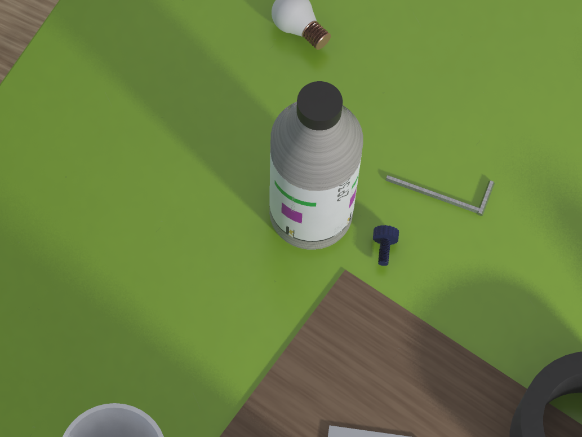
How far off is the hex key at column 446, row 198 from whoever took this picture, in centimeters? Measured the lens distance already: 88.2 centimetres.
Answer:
88.2 centimetres
